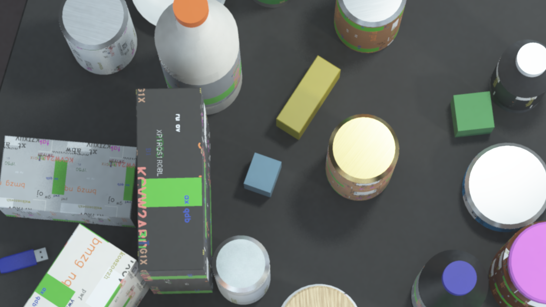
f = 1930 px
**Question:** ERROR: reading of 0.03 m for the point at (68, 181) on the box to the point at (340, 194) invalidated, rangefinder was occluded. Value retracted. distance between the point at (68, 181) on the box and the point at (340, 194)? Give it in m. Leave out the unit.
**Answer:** 0.27

